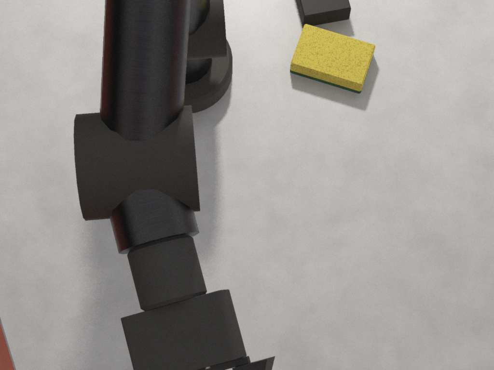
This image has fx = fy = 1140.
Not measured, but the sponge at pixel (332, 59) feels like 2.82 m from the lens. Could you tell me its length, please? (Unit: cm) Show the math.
Depth ≈ 136.9 cm
Endpoints: (296, 47), (368, 69)
Span in the image = √((368 − 296)² + (69 − 47)²) = 75 px
True span = depth × span in the image / focal length = 136.9 × 75 / 1140 = 9.0 cm
